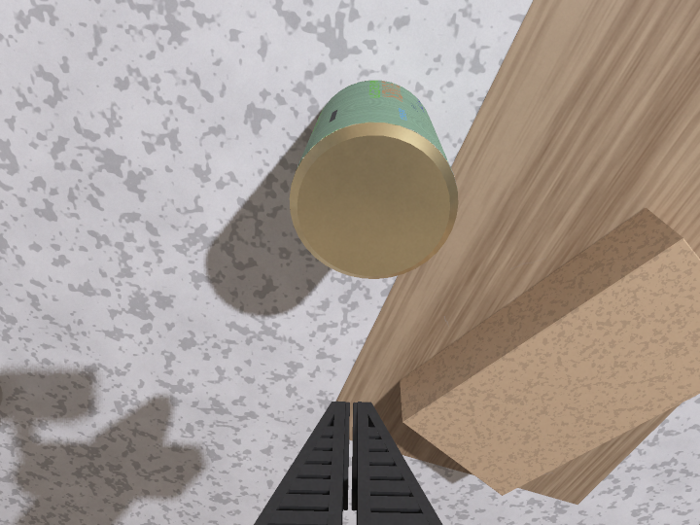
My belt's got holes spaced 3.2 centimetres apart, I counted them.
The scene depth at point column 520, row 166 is 30.5 centimetres.
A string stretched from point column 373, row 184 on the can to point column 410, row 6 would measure 12.8 centimetres.
